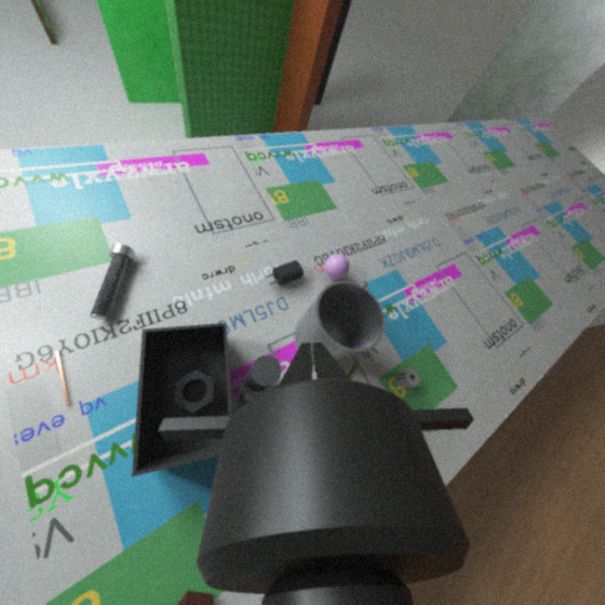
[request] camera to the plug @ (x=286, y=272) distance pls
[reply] ~35.8 cm
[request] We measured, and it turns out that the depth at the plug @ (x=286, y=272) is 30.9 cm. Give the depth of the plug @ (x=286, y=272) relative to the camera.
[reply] 30.9 cm
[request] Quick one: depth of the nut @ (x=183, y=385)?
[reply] ~22.7 cm
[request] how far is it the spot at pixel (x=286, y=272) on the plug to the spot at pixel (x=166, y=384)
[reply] ~17.8 cm
